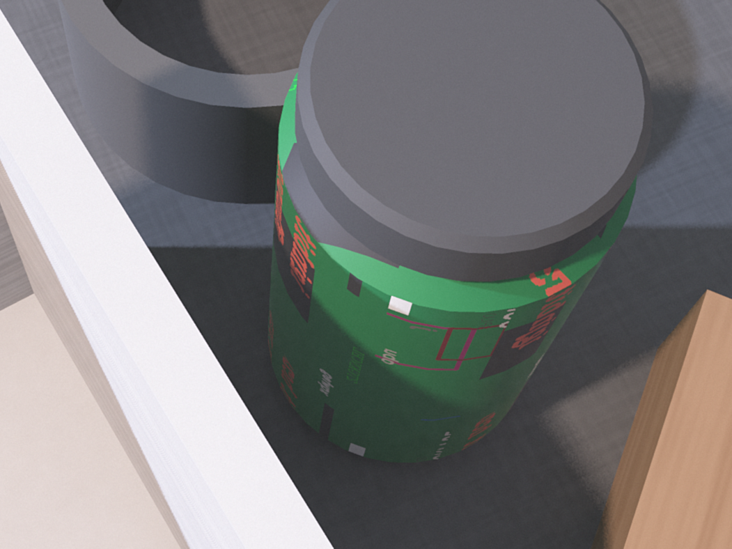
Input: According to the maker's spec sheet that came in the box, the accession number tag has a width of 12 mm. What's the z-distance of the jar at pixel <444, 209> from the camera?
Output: 202 mm.
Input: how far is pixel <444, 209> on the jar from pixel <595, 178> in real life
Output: 25 mm.
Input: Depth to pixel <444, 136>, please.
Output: 208 mm.
